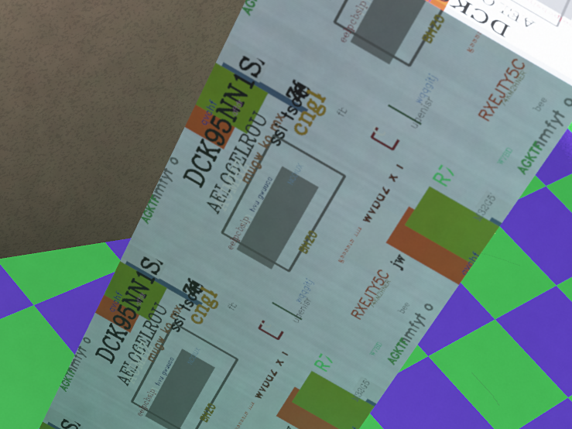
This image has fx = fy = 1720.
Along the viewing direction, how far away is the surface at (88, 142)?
about 498 mm
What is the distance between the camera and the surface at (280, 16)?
about 362 mm
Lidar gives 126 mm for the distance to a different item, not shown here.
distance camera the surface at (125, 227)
about 543 mm
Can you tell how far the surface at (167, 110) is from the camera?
about 505 mm
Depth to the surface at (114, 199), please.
about 528 mm
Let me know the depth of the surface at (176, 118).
about 510 mm
